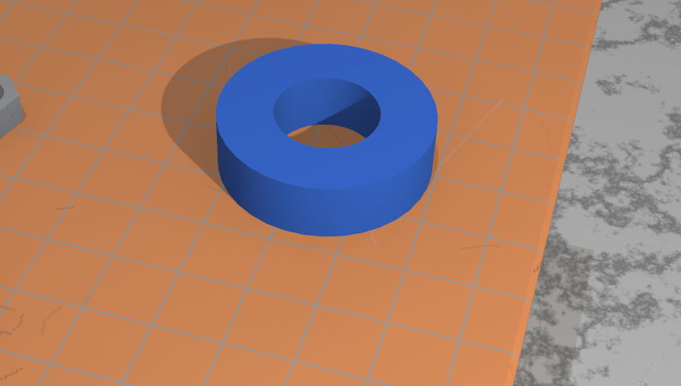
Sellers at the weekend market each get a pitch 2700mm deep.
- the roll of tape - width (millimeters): 64
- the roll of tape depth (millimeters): 351
